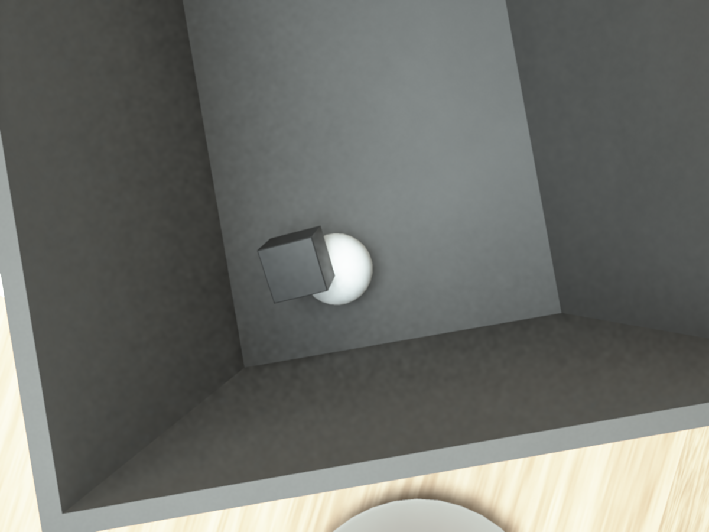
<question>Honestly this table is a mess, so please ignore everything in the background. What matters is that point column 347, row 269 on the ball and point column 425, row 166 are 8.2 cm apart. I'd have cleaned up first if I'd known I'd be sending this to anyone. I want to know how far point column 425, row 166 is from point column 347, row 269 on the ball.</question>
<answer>It's 8.2 cm.</answer>
